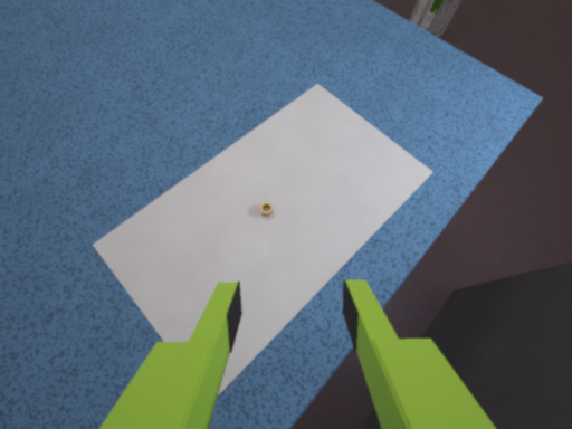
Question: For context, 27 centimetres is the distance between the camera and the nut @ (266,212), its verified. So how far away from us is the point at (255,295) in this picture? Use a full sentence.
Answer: Relative to the camera, the point at (255,295) sits at a depth of 24.6 centimetres.

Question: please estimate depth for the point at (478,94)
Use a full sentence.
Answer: Measured from the camera, the point at (478,94) is 35.2 centimetres away.

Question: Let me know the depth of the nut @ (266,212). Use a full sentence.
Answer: Along the camera's viewing axis, the nut @ (266,212) is 27 centimetres out.

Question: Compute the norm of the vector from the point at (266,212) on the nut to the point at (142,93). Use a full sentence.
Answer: The direct distance between the point at (266,212) on the nut and the point at (142,93) works out to 21.6 centimetres.

